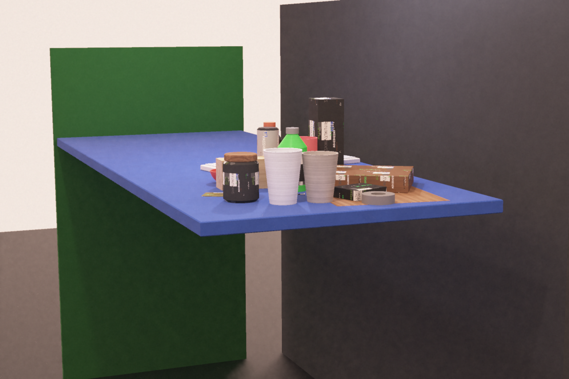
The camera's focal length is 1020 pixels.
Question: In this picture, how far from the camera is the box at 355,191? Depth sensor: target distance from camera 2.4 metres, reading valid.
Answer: 2.4 metres

